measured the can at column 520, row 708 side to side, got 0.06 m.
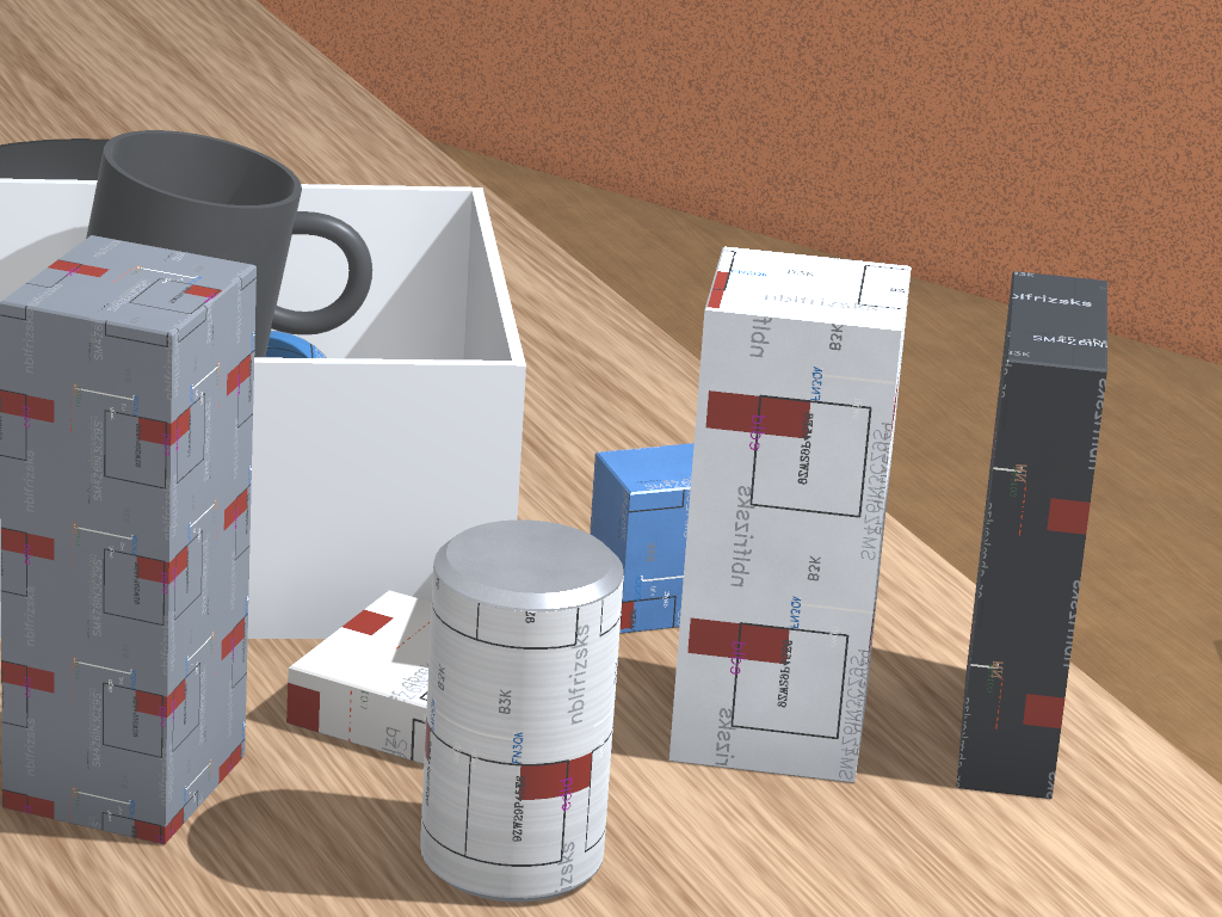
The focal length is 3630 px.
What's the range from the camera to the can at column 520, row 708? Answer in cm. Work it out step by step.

Real size: about 6.0 cm, as given
Edge pixels: (427, 705), (612, 716)
Apparent size = sqrt((612 - 427)^2 + (716 - 705)^2) = 185 px
Depth = focal length * real size / apparent size = 3630 * 6.0 / 185 = 117.7 cm
